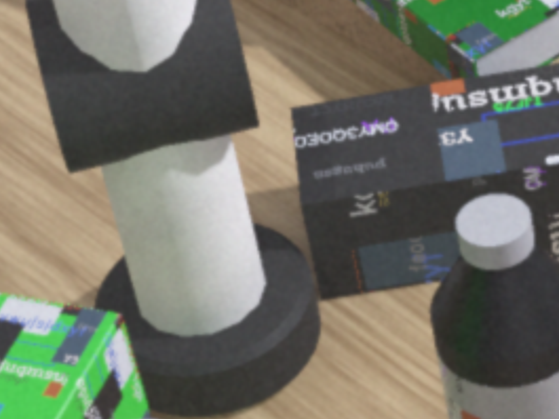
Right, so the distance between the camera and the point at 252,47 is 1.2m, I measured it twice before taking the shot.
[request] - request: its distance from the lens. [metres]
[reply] 1.2
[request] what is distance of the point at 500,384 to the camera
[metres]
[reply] 0.9
